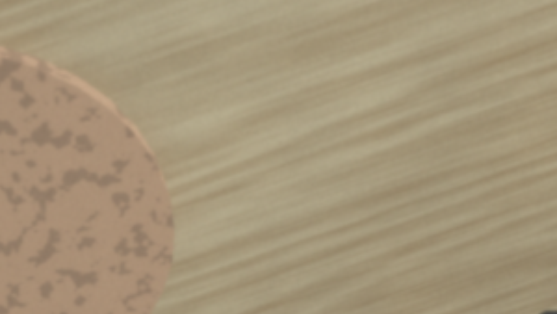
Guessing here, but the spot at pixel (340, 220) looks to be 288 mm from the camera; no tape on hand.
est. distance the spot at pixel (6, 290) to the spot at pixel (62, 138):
36 mm
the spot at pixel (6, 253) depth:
161 mm
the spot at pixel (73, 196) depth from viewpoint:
158 mm
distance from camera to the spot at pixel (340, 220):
184 mm
